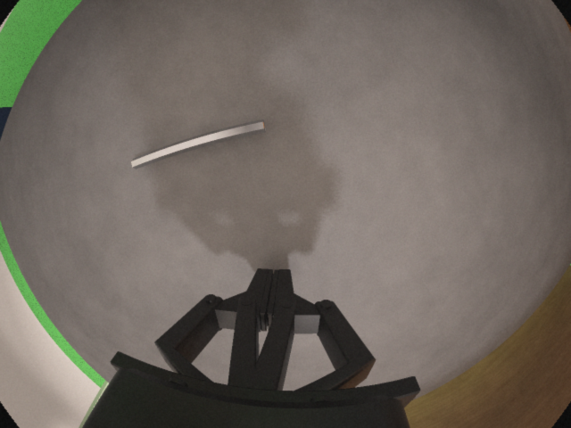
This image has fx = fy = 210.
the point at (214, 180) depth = 9.6 cm
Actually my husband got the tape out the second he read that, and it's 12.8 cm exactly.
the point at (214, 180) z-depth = 12.8 cm
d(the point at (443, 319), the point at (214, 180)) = 26.7 cm
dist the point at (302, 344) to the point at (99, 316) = 25.7 cm
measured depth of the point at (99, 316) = 17.7 cm
